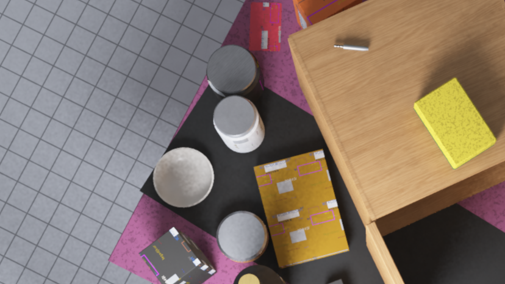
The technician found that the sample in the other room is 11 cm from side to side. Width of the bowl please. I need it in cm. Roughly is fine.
10 cm
